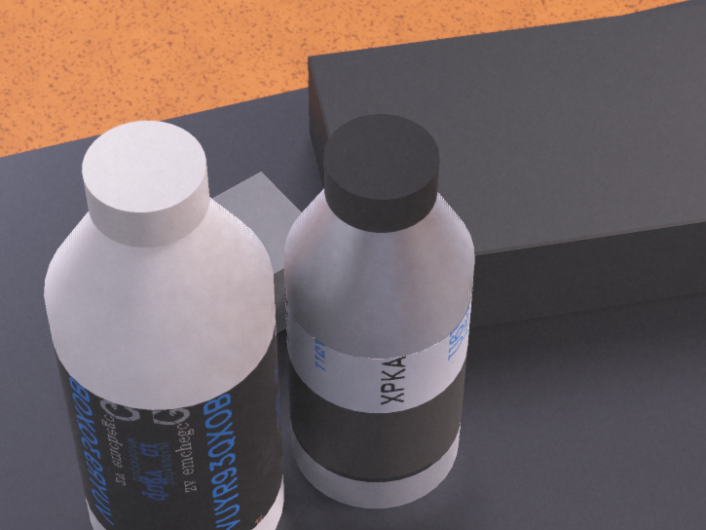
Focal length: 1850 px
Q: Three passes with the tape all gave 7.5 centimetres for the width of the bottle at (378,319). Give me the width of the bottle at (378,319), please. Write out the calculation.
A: Real span ≈ 7.5 cm (as stated)
No estimate is needed, so the answer is 7.5 cm.
